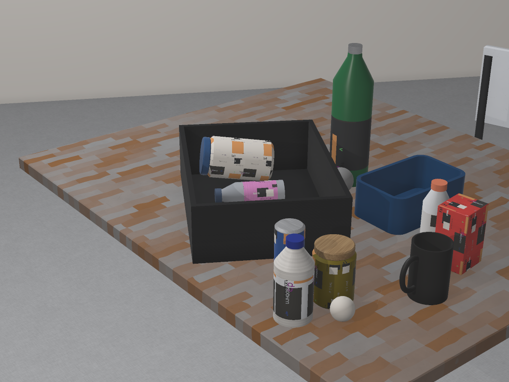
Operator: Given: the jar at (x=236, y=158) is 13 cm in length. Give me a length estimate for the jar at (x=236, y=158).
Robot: 13 cm
